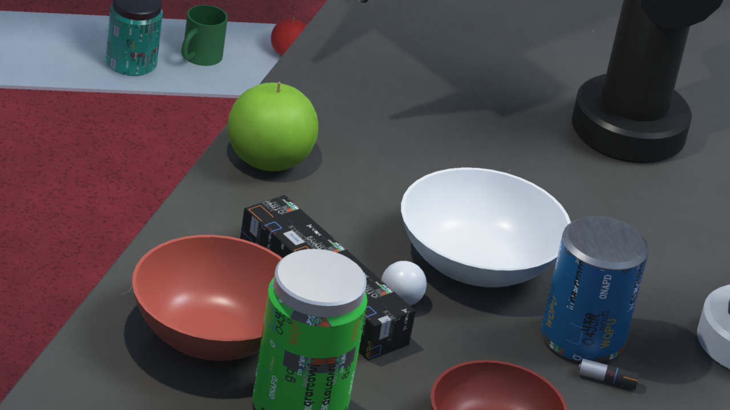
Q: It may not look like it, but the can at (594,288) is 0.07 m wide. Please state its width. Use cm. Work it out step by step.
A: Physical size ~ 7.0 cm (your figure)
Answer: 7.0 cm
